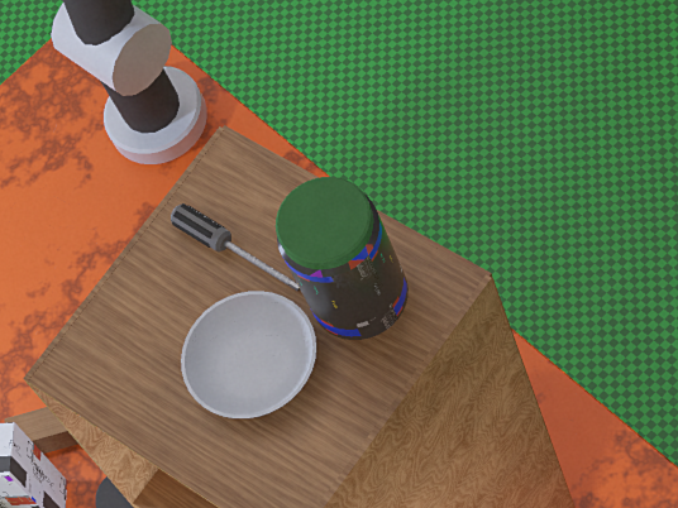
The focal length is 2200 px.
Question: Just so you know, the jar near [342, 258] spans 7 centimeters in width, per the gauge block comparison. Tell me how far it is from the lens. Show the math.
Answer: Real span ≈ 7.0 cm (your figure)
Opposite edges: (296, 282), (386, 234)
Span in the image = sqrt((386 - 296)^2 + (282 - 234)^2) = 102 px
Depth = focal length * real span / span in the image = 2200 * 7.0 / 102 = 151.0 cm
